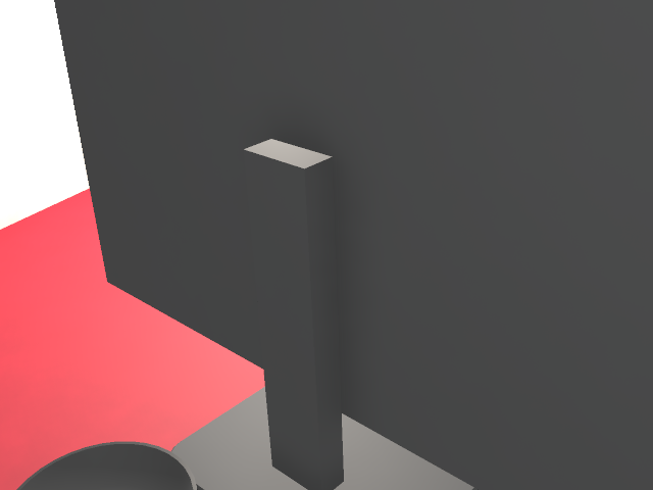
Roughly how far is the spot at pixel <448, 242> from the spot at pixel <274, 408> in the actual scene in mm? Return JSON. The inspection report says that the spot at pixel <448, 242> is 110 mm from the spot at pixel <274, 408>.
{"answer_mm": 110}

